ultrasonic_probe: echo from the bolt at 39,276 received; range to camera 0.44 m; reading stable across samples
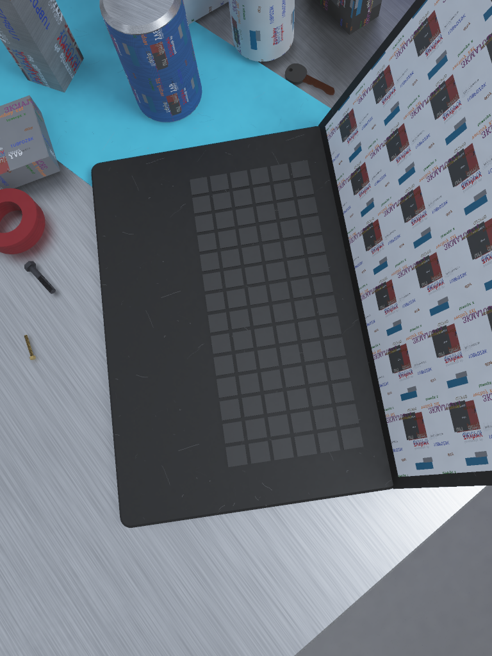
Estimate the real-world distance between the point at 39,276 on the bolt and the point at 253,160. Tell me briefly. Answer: 0.198 m
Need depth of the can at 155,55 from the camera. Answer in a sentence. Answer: The depth is 0.392 m.
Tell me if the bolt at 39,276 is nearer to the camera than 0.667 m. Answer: yes
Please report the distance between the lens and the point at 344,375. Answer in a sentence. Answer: That's 0.398 m.
